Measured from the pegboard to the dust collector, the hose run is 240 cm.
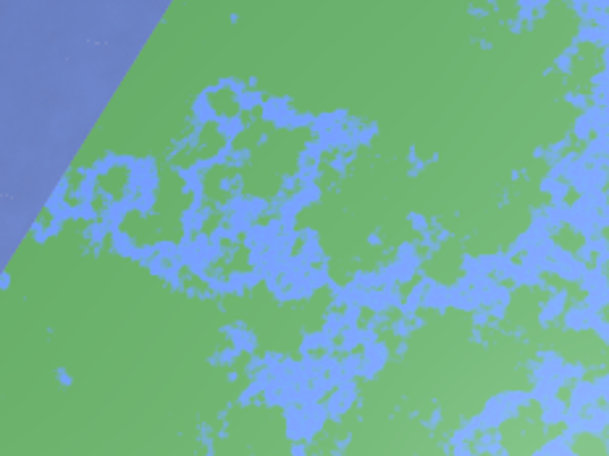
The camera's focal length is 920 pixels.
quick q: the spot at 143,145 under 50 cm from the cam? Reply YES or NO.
YES
